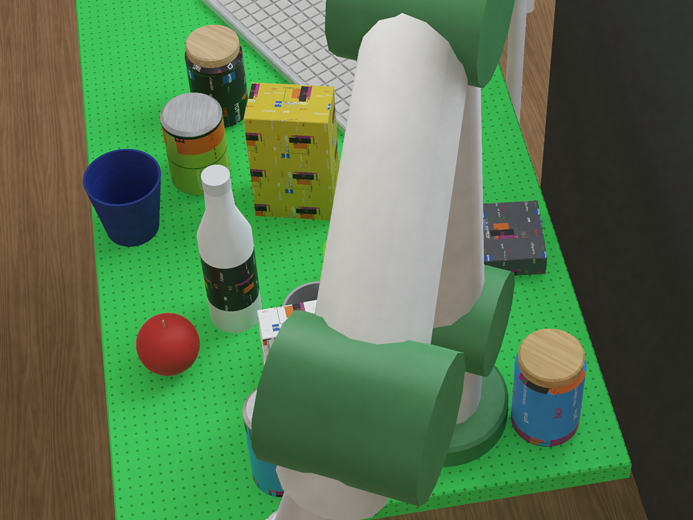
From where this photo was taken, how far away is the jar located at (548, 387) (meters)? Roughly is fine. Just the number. 1.58
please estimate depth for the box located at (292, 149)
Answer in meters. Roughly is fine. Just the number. 1.8
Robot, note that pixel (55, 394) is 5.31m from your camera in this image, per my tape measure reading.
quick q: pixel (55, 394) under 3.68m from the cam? no
